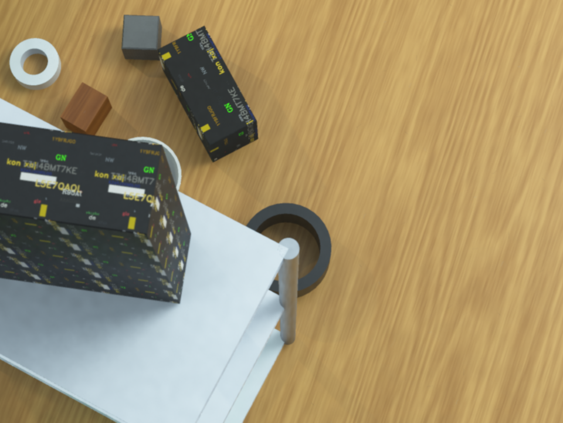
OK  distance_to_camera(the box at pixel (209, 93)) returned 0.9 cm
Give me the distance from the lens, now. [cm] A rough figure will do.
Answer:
It looks closer to 161 cm, so I'd double-check that 0.9 cm.
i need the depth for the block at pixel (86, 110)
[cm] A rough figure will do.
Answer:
164 cm or so.
